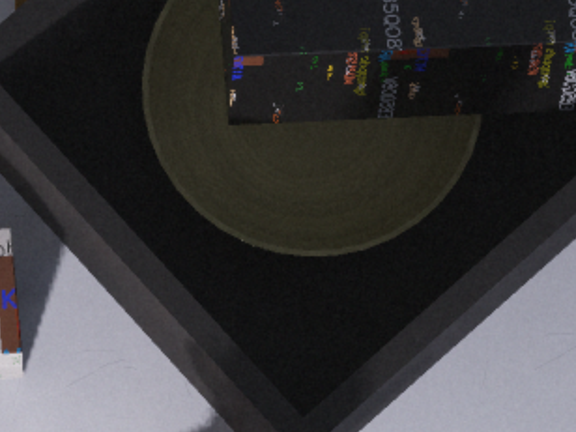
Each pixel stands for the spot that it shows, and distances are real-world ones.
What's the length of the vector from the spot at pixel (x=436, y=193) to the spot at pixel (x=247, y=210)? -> 10 cm
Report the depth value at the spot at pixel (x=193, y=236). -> 259 cm
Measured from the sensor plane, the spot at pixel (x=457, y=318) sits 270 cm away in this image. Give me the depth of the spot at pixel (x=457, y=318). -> 270 cm
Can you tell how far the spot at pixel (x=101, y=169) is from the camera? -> 284 cm
